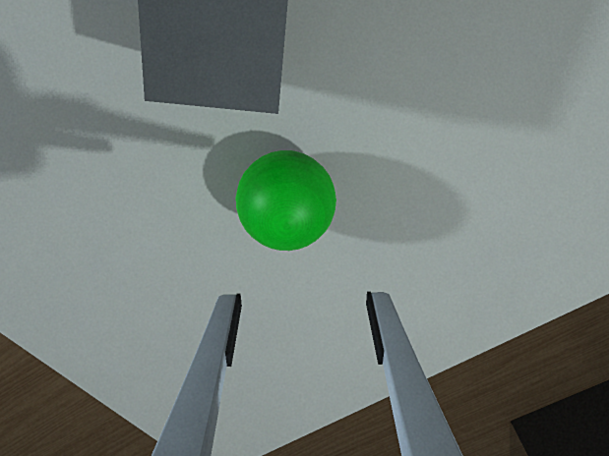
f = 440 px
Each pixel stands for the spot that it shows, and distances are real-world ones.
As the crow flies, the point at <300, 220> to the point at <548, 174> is 17 centimeters.
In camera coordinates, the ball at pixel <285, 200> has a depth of 22.2 centimeters.
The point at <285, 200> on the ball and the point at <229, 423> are 25.8 centimeters apart.
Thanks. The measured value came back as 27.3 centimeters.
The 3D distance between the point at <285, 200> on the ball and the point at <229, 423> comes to 27.3 centimeters.
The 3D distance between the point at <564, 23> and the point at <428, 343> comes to 25 centimeters.
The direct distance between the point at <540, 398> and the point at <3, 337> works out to 169.7 centimeters.
